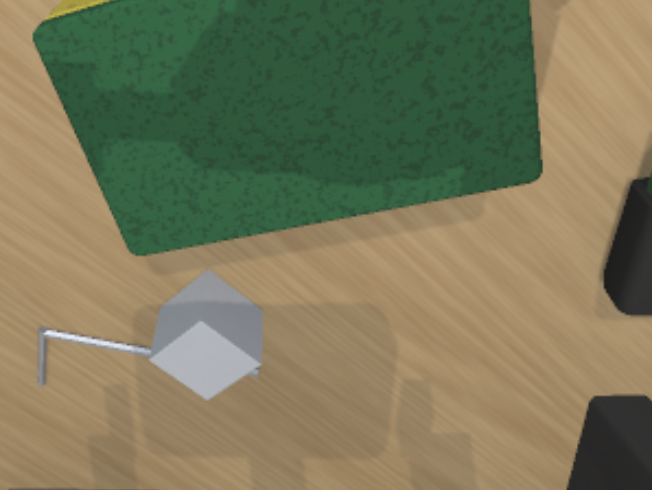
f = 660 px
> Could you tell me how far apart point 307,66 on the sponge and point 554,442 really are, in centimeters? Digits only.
20.4
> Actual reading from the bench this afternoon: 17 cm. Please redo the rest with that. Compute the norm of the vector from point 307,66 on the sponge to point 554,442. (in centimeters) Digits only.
17
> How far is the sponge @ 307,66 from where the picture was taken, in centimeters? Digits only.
11.8
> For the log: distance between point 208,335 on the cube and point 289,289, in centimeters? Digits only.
3.1
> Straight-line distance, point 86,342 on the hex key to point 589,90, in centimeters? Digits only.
15.5
